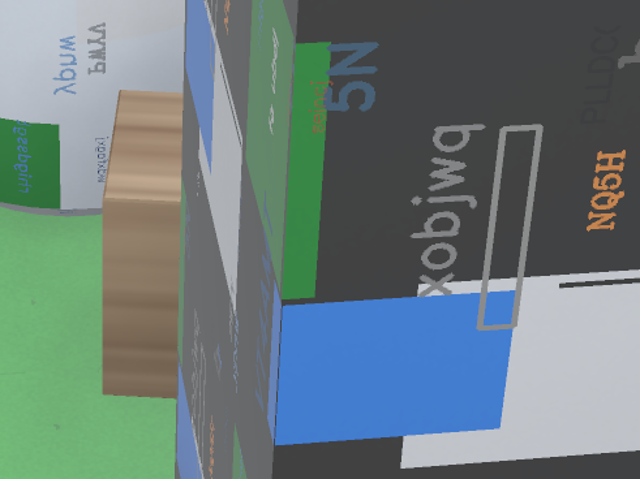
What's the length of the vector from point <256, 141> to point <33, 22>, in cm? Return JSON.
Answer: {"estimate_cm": 14.9}
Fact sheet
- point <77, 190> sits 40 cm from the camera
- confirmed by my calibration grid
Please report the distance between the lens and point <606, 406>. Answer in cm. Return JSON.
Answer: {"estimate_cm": 24.3}
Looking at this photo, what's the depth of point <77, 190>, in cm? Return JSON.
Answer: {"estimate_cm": 40}
